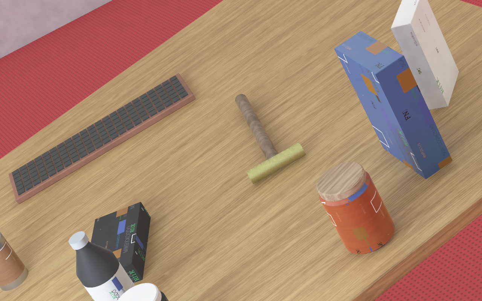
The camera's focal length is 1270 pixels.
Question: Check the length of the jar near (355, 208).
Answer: 0.15 m

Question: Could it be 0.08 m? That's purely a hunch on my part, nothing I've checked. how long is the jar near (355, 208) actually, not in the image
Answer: 0.15 m

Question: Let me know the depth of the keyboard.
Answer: 2.7 m

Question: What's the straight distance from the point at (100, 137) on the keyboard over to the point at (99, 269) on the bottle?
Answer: 0.7 m

